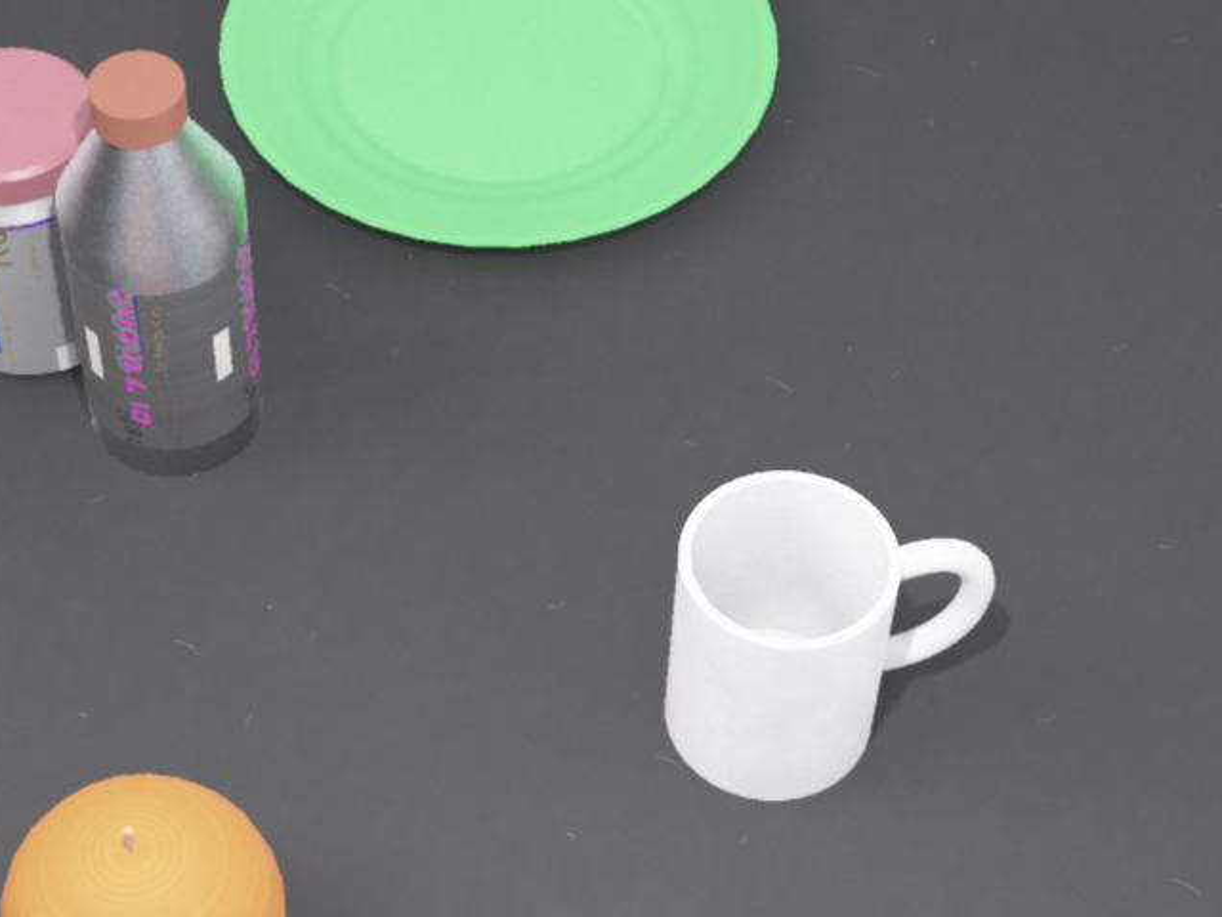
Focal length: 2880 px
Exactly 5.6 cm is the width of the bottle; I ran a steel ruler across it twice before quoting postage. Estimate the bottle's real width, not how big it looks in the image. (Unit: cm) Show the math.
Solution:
Physical size = 5.6 cm (from the question)
So the width is 5.6 cm.
